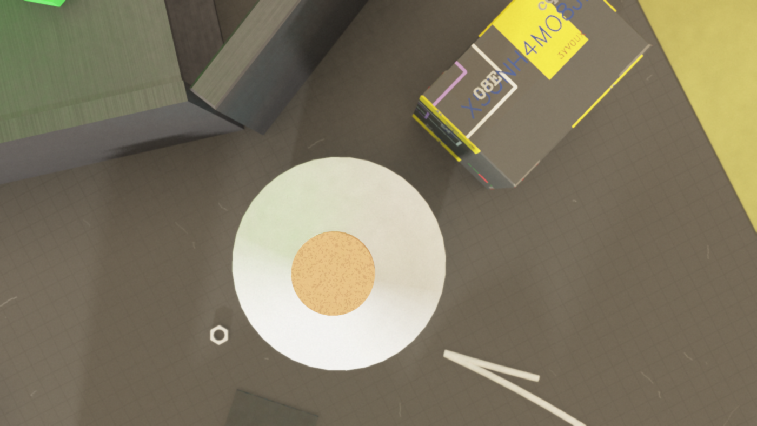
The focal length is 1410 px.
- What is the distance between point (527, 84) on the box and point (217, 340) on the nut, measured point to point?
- approx 0.265 m
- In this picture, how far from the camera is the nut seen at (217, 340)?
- That's 0.808 m.
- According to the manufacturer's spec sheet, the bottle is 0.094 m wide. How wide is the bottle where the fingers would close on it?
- Based on your figure, 0.094 m.
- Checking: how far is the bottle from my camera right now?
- 0.544 m.
